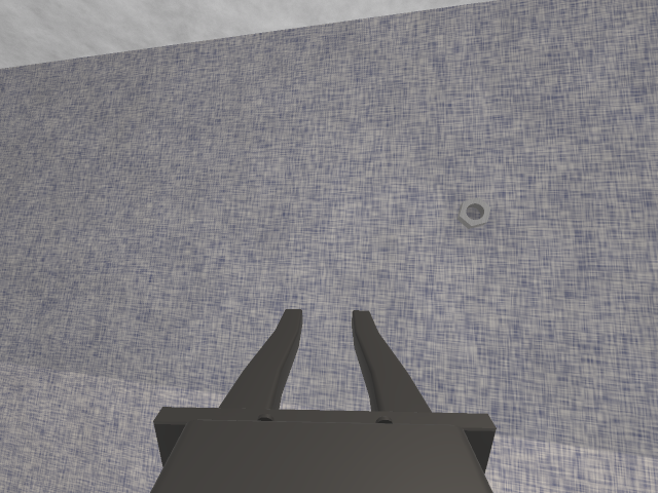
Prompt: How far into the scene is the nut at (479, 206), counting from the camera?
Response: Estimated at 0.295 m.

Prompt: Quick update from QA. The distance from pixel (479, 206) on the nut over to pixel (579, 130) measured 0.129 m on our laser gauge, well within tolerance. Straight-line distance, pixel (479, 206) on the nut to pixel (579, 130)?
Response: 0.129 m

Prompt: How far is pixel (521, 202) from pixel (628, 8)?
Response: It comes to 0.238 m.

